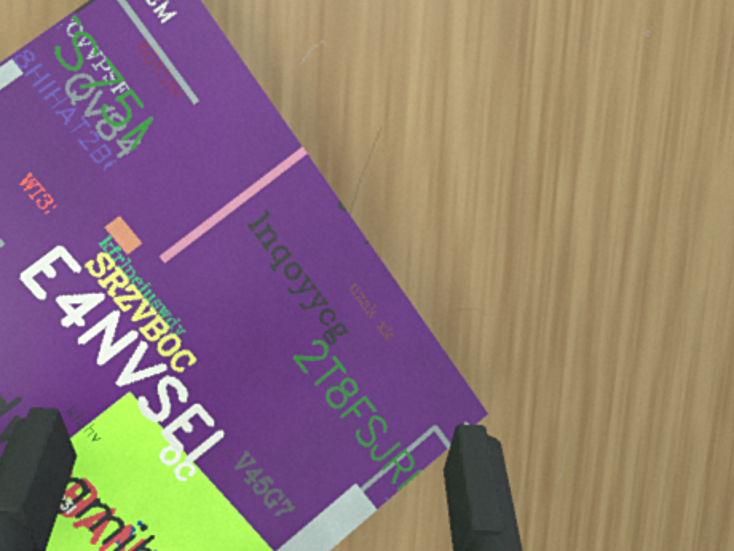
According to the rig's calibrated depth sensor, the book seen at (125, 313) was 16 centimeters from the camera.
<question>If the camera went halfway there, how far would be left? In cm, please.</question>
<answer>It works out to 8 centimeters.</answer>
